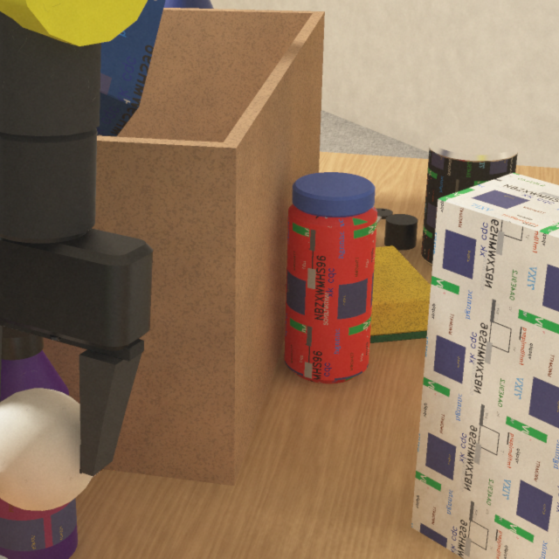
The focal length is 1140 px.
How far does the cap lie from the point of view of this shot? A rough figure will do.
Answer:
About 1.05 m
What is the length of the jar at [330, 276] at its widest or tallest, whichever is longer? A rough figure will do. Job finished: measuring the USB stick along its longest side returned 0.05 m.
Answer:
About 0.15 m
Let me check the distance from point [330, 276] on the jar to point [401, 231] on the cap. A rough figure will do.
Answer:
About 0.29 m
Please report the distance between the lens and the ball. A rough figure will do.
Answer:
About 0.51 m
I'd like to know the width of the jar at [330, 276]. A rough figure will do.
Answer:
About 0.06 m
